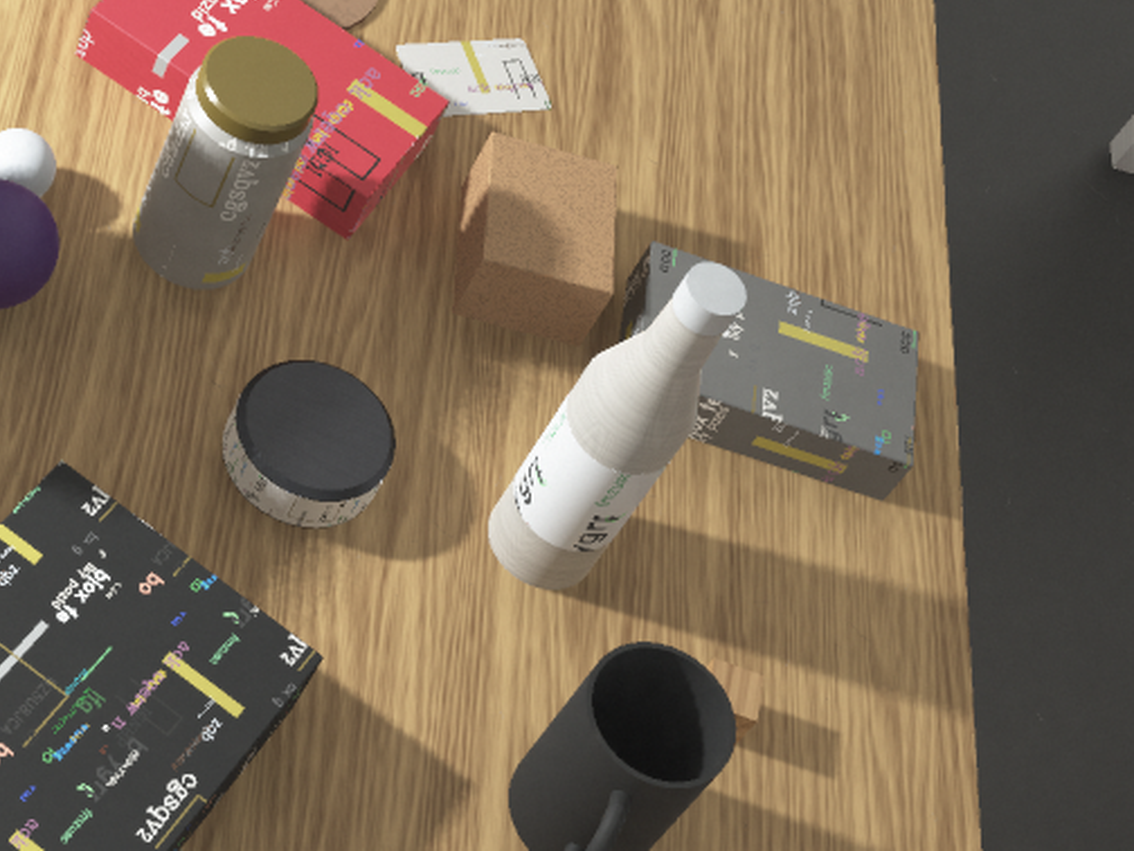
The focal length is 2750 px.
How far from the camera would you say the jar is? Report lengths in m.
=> About 1.38 m
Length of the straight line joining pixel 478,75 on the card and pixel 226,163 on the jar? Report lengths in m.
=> About 0.29 m
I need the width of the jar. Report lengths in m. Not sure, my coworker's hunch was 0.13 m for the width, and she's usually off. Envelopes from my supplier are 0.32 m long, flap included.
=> About 0.07 m
